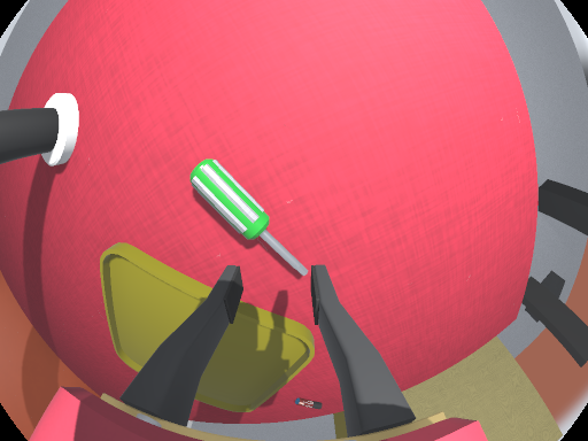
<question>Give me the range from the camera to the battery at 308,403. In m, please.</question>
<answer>0.275</answer>
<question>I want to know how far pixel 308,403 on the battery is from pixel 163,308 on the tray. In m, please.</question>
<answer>0.284</answer>
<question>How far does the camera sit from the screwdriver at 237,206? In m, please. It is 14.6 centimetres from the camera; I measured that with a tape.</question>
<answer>0.146</answer>
